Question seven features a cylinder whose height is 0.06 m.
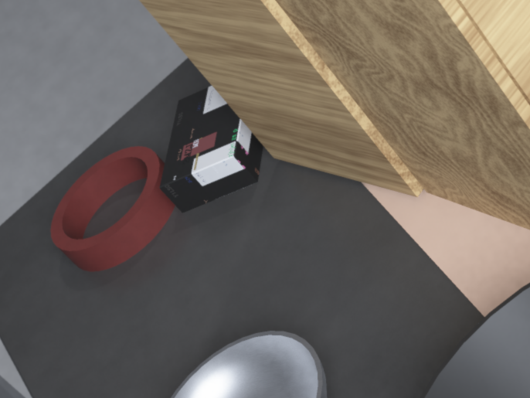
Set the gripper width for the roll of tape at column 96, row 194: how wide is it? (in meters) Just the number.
0.094
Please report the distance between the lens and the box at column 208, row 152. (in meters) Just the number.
1.085
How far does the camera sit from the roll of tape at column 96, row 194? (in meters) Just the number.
1.167
